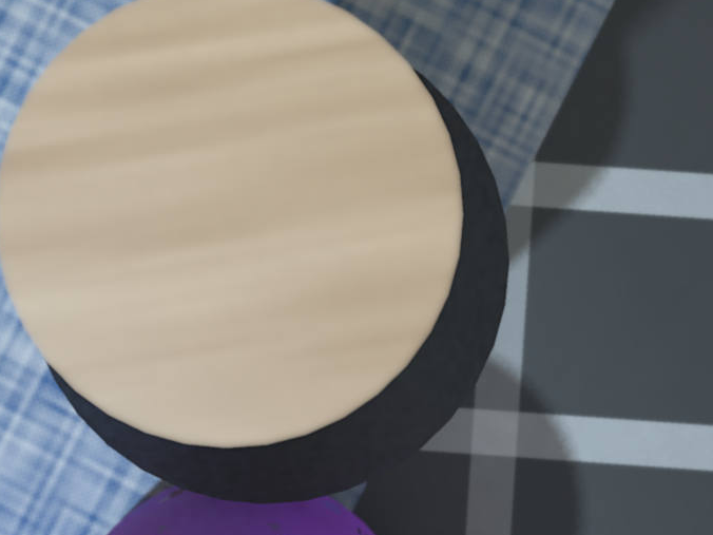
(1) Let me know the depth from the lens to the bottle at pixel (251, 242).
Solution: around 0.101 m
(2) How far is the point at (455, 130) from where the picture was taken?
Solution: around 0.187 m
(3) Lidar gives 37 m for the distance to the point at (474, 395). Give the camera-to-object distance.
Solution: I think there's been a mix-up: it looks like 0.334 m, not 37 m.
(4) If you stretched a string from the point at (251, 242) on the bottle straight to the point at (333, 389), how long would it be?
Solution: around 0.011 m
